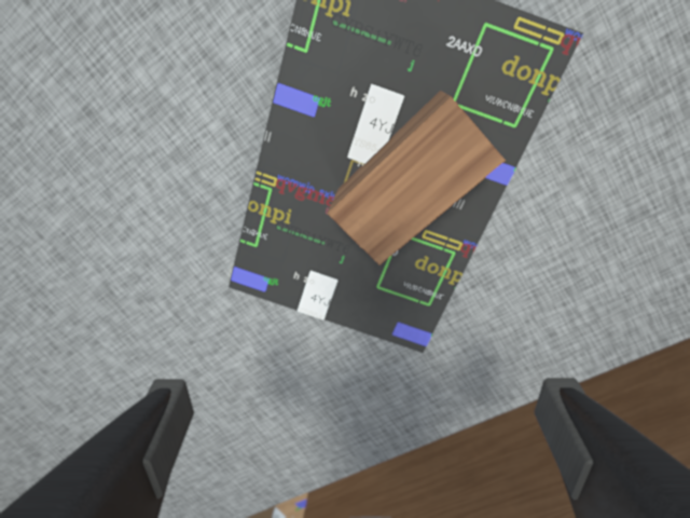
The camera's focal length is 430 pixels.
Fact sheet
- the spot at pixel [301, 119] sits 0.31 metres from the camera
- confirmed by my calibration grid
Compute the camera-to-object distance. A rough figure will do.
0.31 metres.
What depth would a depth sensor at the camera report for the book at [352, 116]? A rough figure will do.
0.31 metres.
